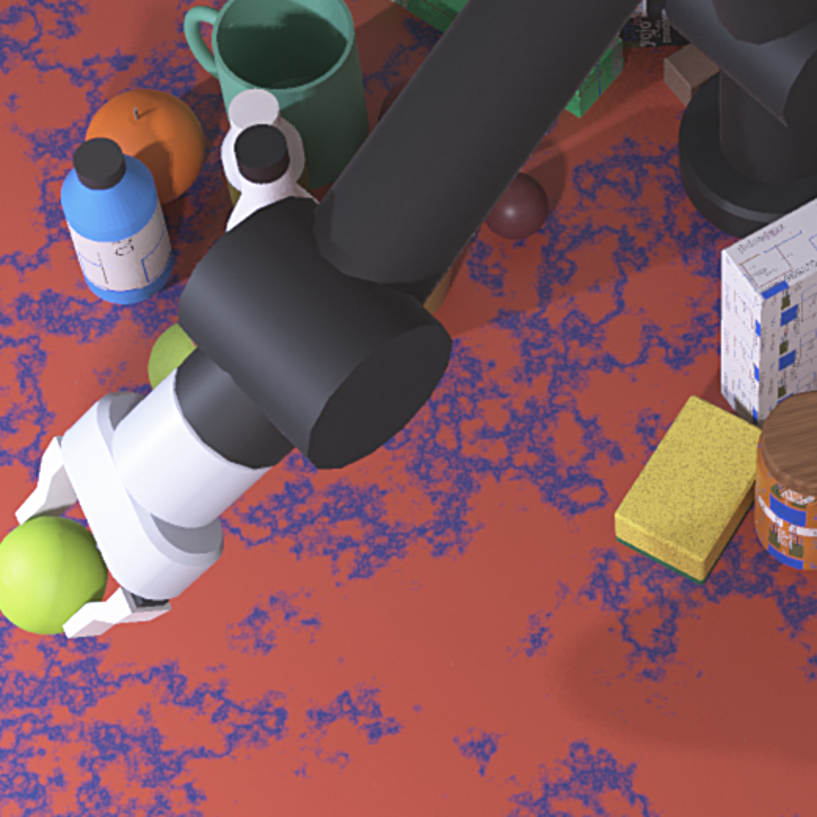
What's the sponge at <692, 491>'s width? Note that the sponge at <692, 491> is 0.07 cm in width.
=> About 0.07 m, going by the photo. Is 0.07 cm a typo?
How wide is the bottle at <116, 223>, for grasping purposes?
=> ~0.06 m
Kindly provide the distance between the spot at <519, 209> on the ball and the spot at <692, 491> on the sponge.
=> ~0.22 m
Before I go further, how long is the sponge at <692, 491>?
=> ~0.1 m
